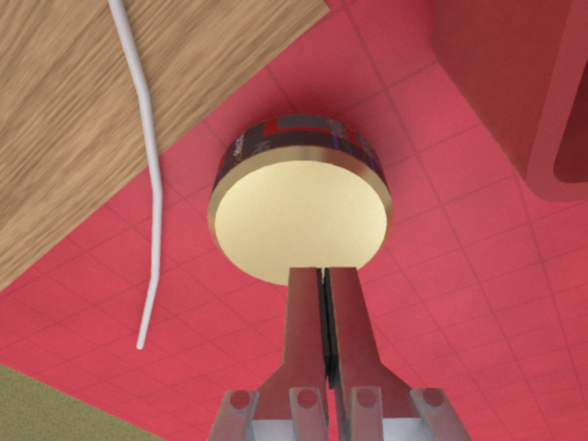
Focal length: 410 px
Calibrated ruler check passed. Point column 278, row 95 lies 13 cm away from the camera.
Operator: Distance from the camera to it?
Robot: 13 cm
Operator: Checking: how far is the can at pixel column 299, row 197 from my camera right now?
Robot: 12.5 cm
